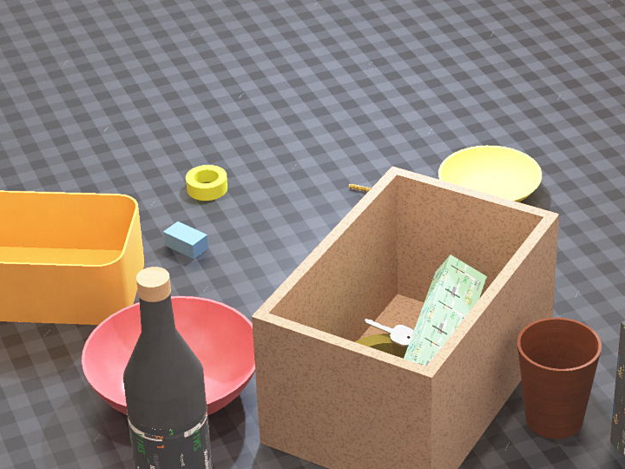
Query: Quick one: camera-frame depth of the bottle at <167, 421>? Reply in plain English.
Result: The distance between the lens and the bottle at <167, 421> is 1.64 m.
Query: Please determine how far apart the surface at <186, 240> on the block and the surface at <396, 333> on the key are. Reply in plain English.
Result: Taking depth into account, the surface at <186, 240> on the block and the surface at <396, 333> on the key are 0.34 m apart.
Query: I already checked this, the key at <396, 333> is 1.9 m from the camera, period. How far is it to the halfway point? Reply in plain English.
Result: That comes to 0.95 m.
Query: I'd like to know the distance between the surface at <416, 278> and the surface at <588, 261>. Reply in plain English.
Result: The Euclidean distance from the surface at <416, 278> to the surface at <588, 261> measures 0.22 m.
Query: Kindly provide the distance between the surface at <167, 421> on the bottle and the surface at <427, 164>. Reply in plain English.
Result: From the surface at <167, 421> on the bottle to the surface at <427, 164> it is 0.73 m.
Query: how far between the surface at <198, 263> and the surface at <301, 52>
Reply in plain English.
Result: From the surface at <198, 263> to the surface at <301, 52> it is 0.51 m.
